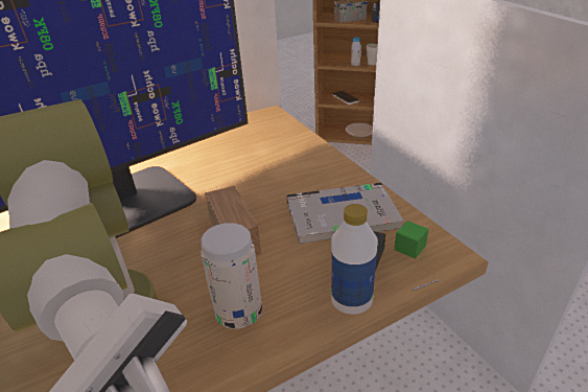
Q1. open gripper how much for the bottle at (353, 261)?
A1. 58 mm

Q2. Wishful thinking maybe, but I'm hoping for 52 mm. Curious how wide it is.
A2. 58 mm

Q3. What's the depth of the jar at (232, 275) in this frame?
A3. 581 mm

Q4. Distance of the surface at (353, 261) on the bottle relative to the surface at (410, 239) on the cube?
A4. 169 mm

